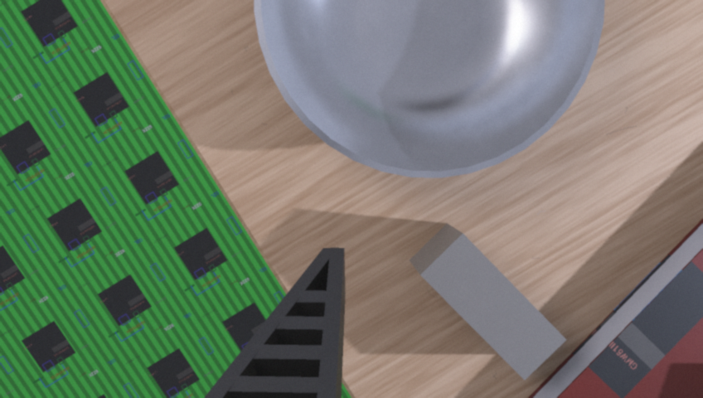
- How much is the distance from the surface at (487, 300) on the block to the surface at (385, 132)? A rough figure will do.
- 9 centimeters
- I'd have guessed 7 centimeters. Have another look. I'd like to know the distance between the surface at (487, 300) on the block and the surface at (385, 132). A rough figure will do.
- 9 centimeters
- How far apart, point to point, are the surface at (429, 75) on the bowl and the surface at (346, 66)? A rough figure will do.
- 4 centimeters
